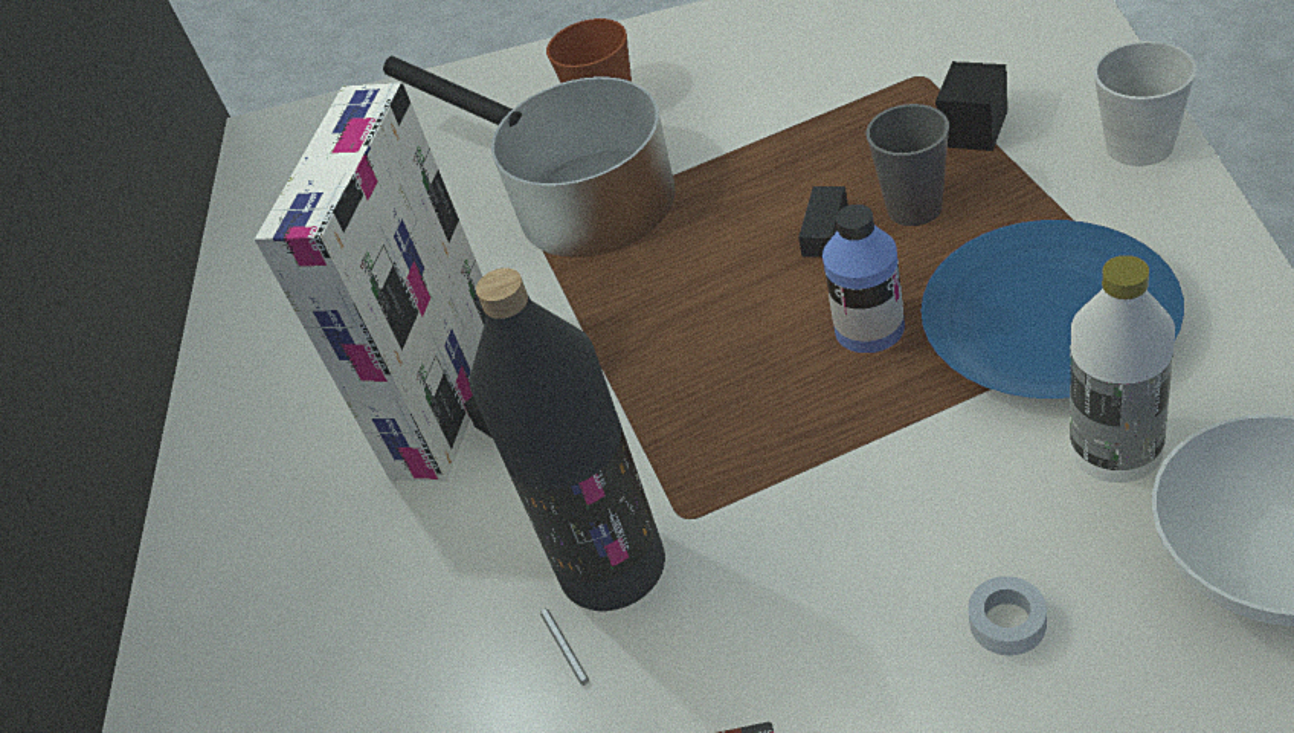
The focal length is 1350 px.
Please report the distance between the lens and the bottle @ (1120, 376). 94.3 cm
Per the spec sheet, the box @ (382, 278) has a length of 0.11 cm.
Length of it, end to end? I think there's been a mix-up: it looks like 30.7 cm, not 0.11 cm.
